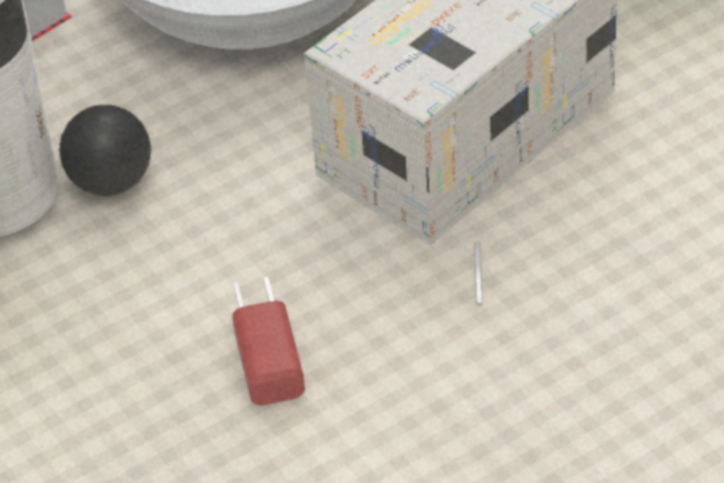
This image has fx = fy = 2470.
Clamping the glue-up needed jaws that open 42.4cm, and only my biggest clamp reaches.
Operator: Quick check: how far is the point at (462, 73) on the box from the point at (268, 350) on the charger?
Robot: Just about 14.1cm.
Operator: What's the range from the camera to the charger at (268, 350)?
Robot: Roughly 99.4cm from the viewpoint.
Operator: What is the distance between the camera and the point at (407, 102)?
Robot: Close to 101cm.
